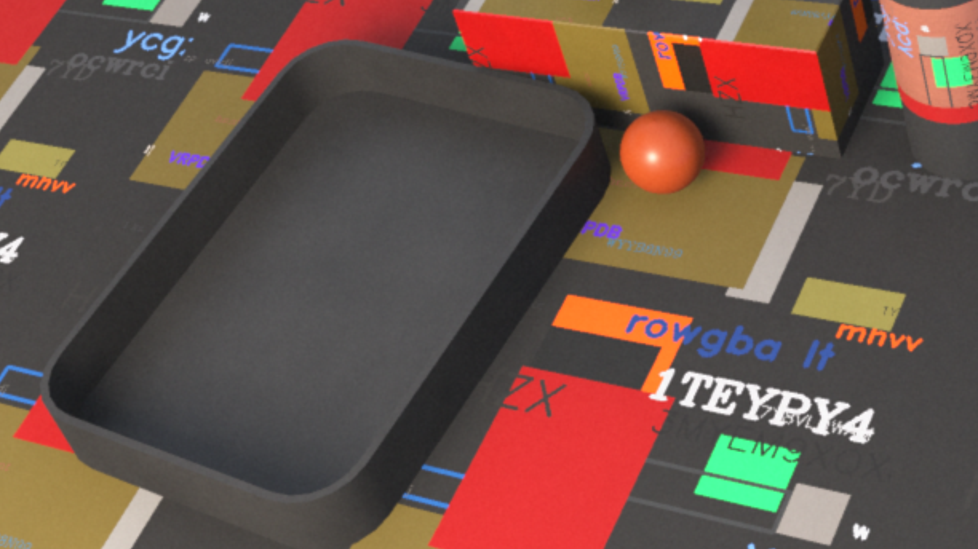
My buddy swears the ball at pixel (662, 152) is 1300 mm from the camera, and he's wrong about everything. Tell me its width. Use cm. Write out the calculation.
Depth ≈ 116.9 cm
Edge pixels: (633, 181), (691, 123)
Apparent size = √((691 − 633)² + (181 − 123)²) = 82 px
Focal length ≈ 2320 px
True size = depth × apparent size ÷ focal length = 116.9 × 82 ÷ 2320 = 4.1 cm
